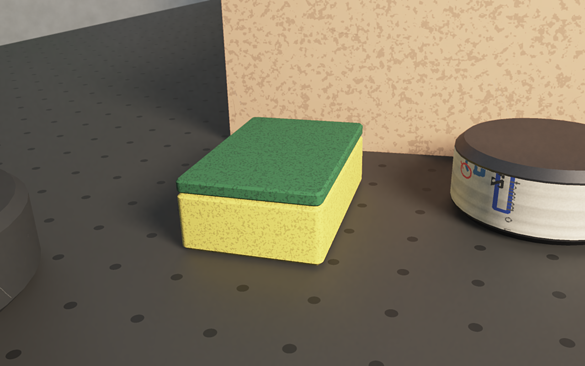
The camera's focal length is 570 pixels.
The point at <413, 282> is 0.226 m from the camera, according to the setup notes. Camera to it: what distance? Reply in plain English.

I'll go with the given 0.226 m.

